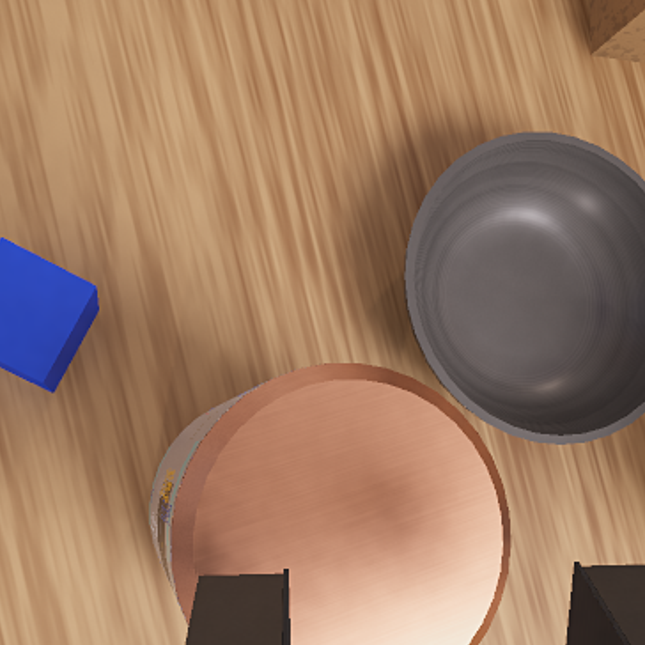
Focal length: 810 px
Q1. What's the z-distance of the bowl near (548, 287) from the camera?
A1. ~303 mm

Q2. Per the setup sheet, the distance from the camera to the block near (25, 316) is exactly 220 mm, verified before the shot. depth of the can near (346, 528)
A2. ~161 mm

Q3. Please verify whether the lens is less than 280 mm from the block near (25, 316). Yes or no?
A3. yes

